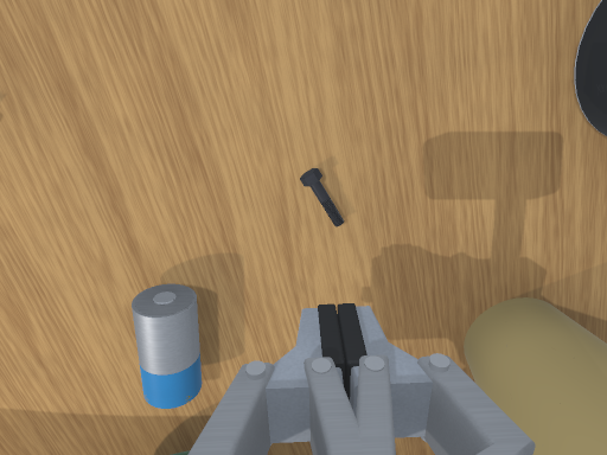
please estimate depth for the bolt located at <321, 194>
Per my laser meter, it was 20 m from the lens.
I think there's been a mix-up: it looks like 20.2 cm, not 20 m.

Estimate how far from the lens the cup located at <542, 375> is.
About 18 cm from the camera.

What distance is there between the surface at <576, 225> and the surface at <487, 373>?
approx 9.5 cm

